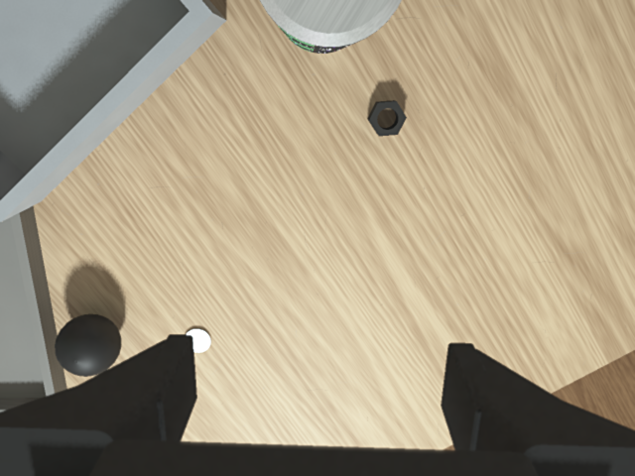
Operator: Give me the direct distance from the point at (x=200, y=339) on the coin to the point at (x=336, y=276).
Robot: 10.4 centimetres
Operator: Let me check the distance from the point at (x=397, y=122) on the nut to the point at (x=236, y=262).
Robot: 13.6 centimetres
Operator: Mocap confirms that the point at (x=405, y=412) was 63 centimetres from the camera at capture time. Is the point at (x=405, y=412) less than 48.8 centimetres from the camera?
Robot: No
